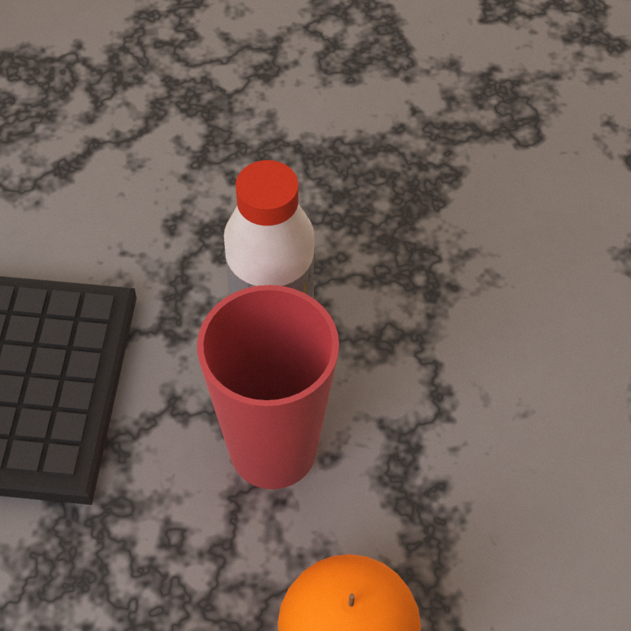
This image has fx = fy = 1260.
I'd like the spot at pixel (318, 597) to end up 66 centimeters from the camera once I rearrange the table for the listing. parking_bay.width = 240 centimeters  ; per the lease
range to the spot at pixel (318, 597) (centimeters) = 57
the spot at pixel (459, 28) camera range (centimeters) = 85
